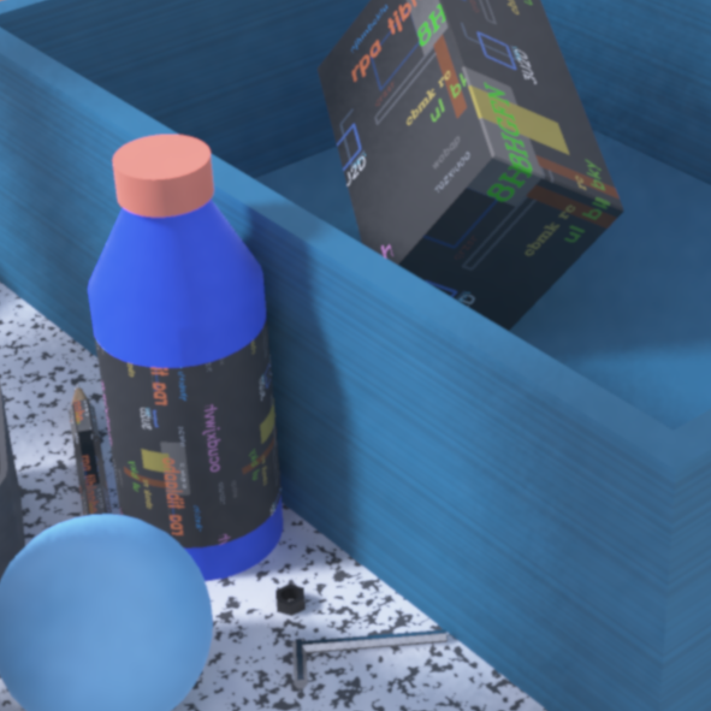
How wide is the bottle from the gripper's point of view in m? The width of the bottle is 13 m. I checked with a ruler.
I think there's been a mix-up: it looks like 0.054 m, not 13 m.

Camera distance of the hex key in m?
0.582 m

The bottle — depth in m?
0.565 m

